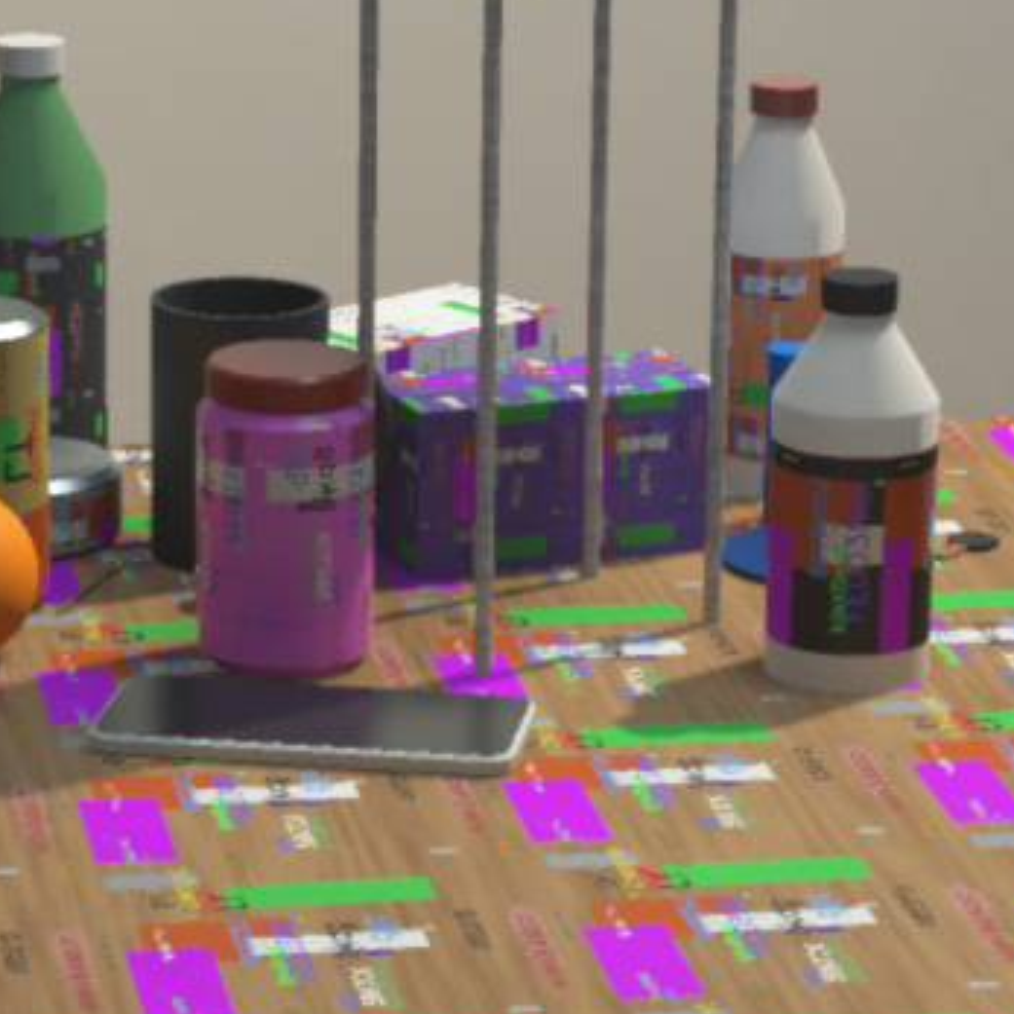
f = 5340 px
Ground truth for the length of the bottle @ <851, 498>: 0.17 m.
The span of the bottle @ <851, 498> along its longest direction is 0.17 m.
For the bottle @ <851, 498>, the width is 0.07 m.
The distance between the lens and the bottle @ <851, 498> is 2.12 m.
